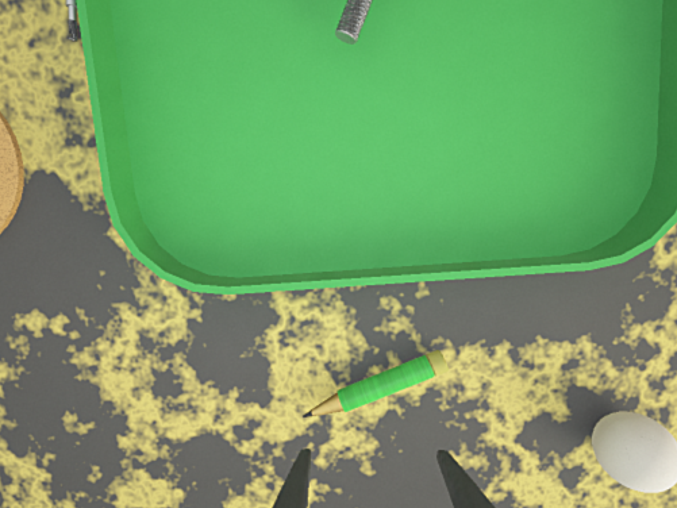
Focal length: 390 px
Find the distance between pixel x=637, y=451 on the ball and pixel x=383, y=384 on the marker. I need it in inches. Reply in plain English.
Straight-line distance, pixel x=637, y=451 on the ball to pixel x=383, y=384 on the marker: 5.3 inches.
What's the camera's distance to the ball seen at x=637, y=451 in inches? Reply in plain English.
The camera depth at the ball seen at x=637, y=451 is 8.1 inches.
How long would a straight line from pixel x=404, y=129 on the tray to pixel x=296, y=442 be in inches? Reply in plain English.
Between pixel x=404, y=129 on the tray and pixel x=296, y=442, the distance is 7.7 inches.
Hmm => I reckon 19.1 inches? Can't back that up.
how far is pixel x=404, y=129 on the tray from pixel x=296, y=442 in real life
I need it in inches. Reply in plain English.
From pixel x=404, y=129 on the tray to pixel x=296, y=442 it is 7.7 inches.
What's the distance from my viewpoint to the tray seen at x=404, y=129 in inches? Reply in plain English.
Seen from the camera, the tray seen at x=404, y=129 lies at a depth of 8.2 inches.
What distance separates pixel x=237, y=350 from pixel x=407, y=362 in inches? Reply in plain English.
Going straight from pixel x=237, y=350 to pixel x=407, y=362 covers 3.9 inches.
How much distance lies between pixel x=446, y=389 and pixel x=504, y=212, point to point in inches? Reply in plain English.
The vector from pixel x=446, y=389 to pixel x=504, y=212 has a length of 4.3 inches.
